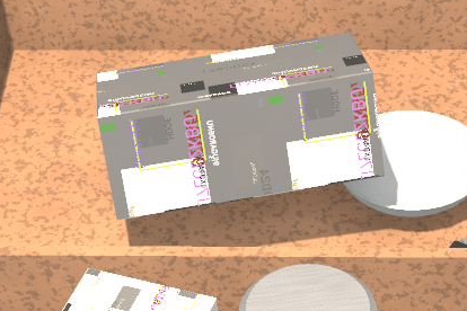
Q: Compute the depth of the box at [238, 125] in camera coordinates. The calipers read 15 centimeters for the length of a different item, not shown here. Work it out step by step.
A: Real size ≈ 16.7 cm
Opposite edges: (103, 147), (375, 102)
Size in pixels = √((375 − 103)² + (147 − 102)²) = 276 px
Focal length ≈ 1650 px
Distance = focal length × real size / size in pixels = 1650 × 16.7 / 276 = 99.8 cm
